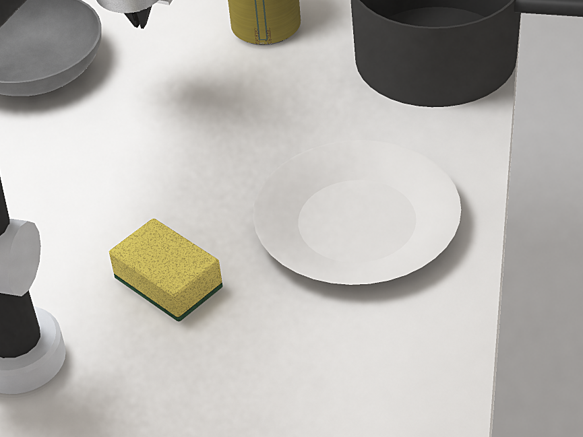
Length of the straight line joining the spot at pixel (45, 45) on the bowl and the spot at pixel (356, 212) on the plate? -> In the real scene, the spot at pixel (45, 45) on the bowl and the spot at pixel (356, 212) on the plate are separated by 0.5m, point to point.
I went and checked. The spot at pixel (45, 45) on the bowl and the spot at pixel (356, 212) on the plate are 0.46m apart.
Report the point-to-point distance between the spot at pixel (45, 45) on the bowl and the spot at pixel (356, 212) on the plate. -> The direct distance between the spot at pixel (45, 45) on the bowl and the spot at pixel (356, 212) on the plate works out to 0.46m.
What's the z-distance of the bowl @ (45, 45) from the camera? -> The bowl @ (45, 45) sits 1.6m from the camera.
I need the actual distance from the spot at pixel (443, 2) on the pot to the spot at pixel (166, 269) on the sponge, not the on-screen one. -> The 3D distance between the spot at pixel (443, 2) on the pot and the spot at pixel (166, 269) on the sponge comes to 0.52m.
